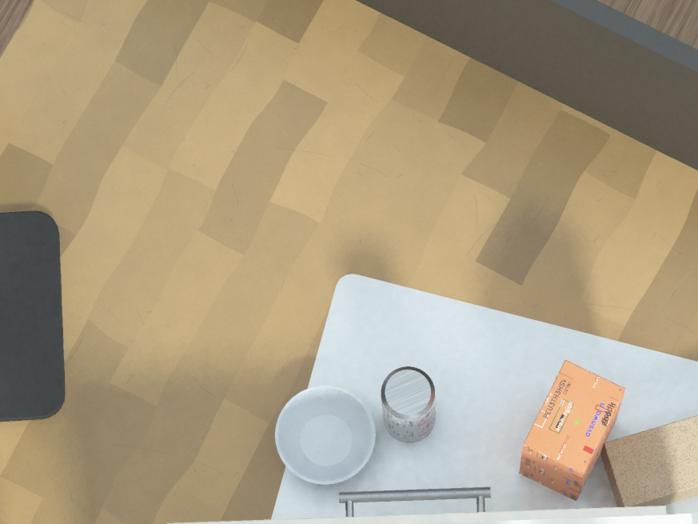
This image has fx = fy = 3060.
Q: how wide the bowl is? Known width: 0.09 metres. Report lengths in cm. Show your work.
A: True span: about 9.0 cm (as stated)
Answer: 9.0 cm
